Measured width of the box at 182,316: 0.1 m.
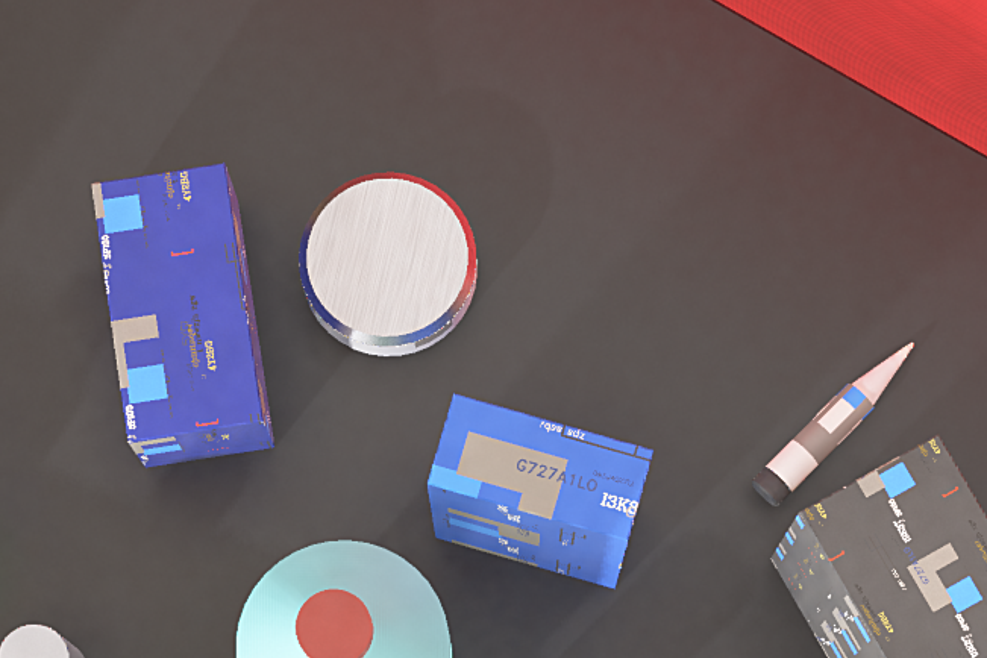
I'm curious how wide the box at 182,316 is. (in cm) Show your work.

True size = 10.0 cm (from the question)
Answer: 10.0 cm
